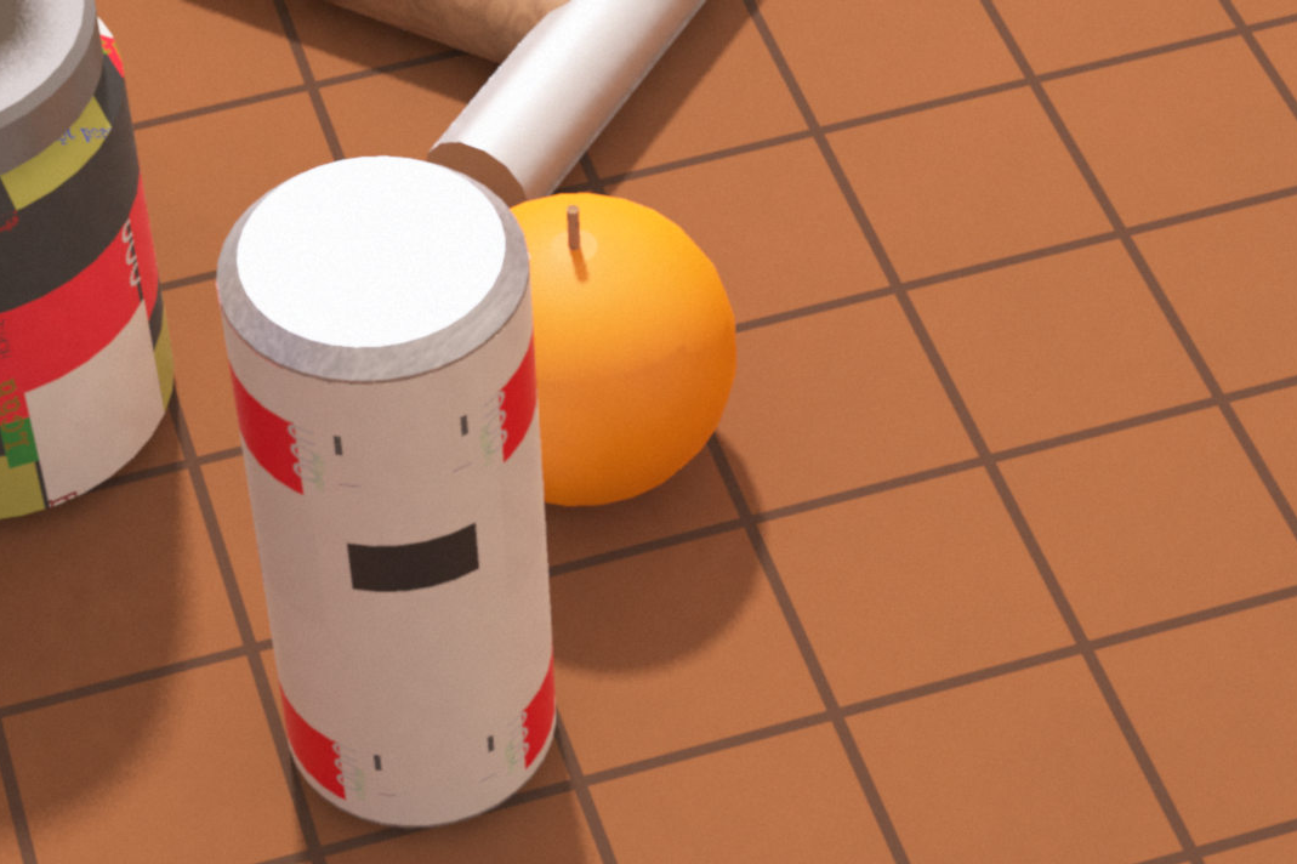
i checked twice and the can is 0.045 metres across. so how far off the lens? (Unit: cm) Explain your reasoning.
Real size = 4.5 cm (given)
Edge pixels: (252, 501), (541, 484)
Size in pixels = sqrt((541 - 252)^2 + (501 - 484)^2) = 289 px
Focal length ≈ 3470 px
Distance = focal length * real size / size in pixels = 3470 * 4.5 / 289 = 54.0 cm
